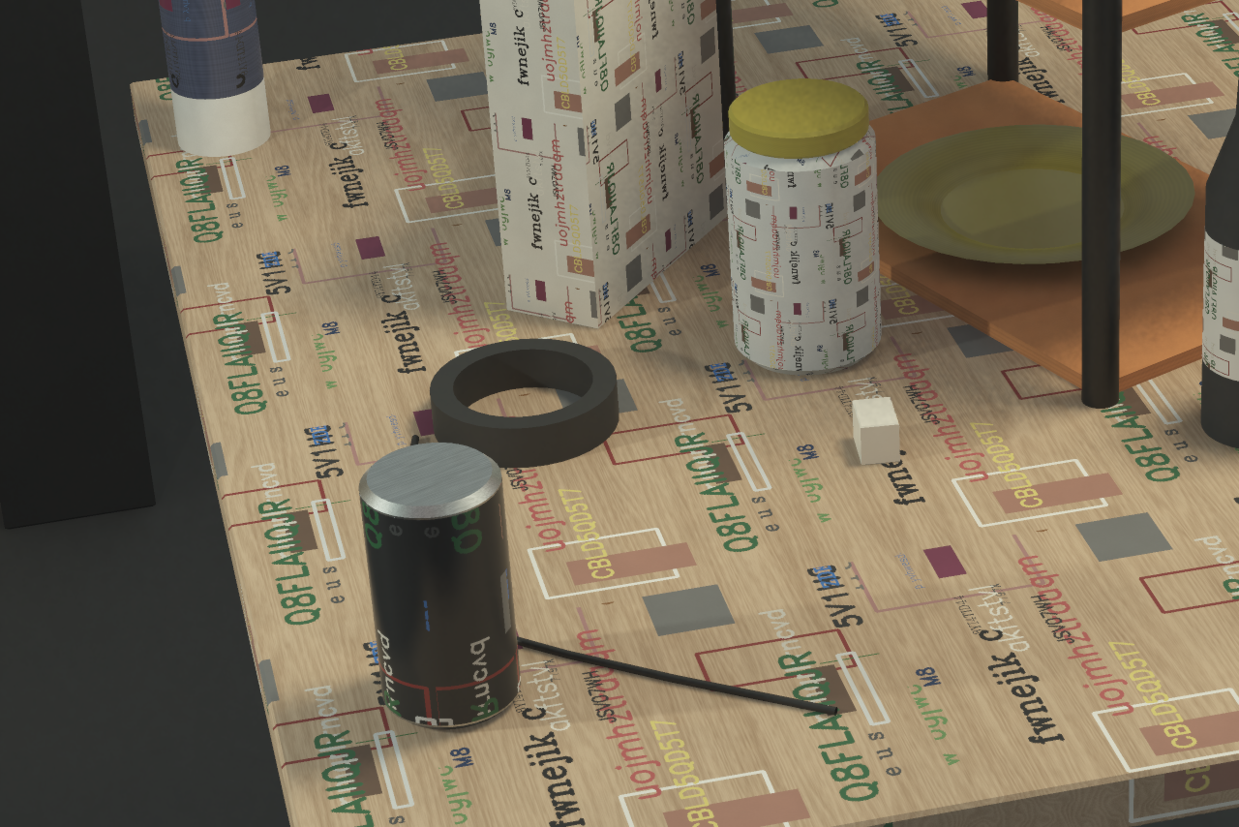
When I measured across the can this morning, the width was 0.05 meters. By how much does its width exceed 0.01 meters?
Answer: 0.04 meters
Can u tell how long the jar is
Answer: around 0.12 meters
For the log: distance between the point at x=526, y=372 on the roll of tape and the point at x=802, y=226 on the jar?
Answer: around 0.14 meters
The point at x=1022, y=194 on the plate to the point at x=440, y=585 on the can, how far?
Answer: around 0.47 meters
